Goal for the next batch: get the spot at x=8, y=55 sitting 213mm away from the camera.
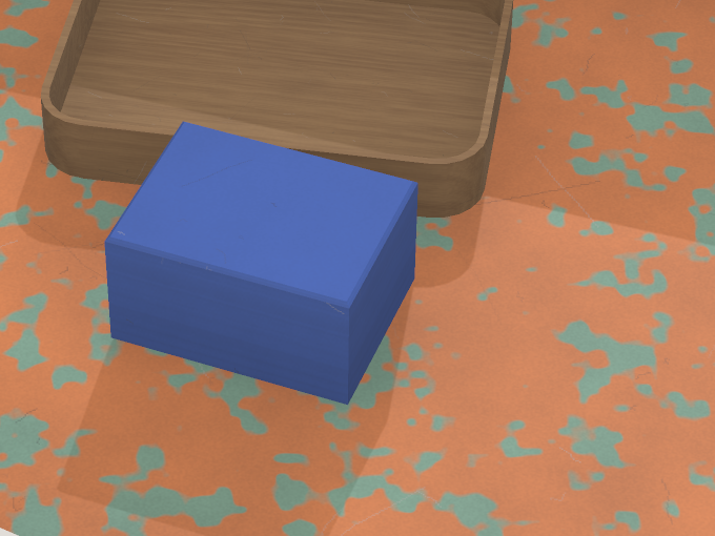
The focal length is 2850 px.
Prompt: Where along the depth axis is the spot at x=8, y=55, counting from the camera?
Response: Somewhere near 742mm.

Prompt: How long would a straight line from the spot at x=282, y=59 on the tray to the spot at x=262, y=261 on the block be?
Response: Looks like 111mm.

